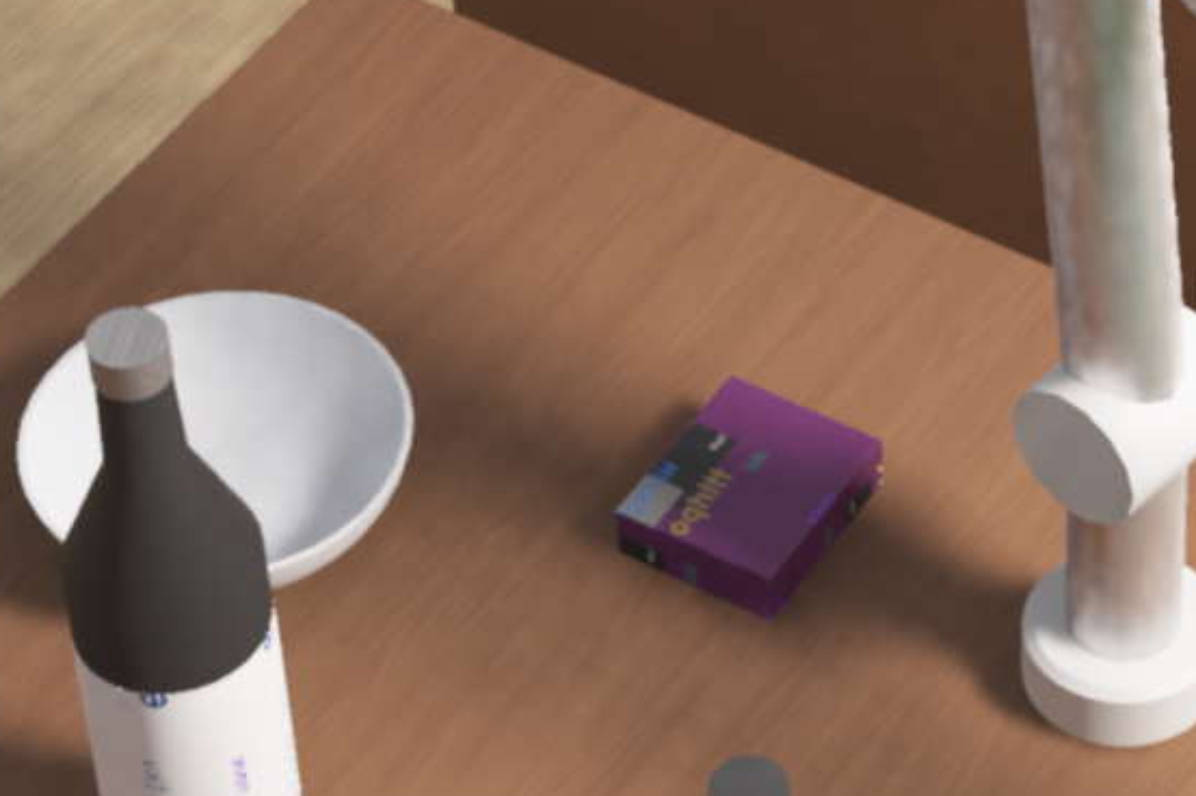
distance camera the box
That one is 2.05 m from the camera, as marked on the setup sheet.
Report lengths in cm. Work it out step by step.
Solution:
Distance from the camera ~ 205.0 cm (given)
So the depth is 205.0 cm.
